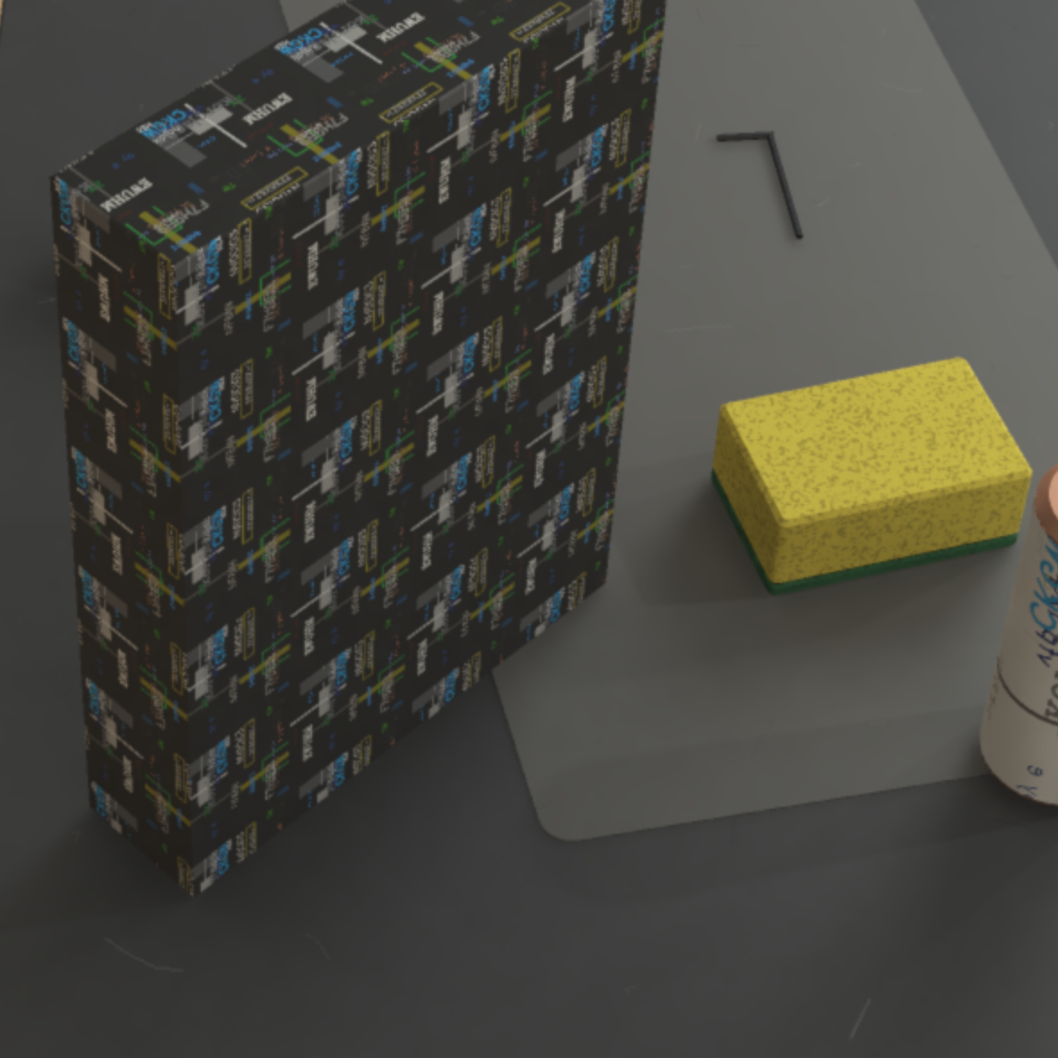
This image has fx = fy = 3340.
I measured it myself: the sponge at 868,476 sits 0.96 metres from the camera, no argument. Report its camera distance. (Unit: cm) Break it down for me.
Distance = 96.0 cm (from the question)
Answer: 96.0 cm
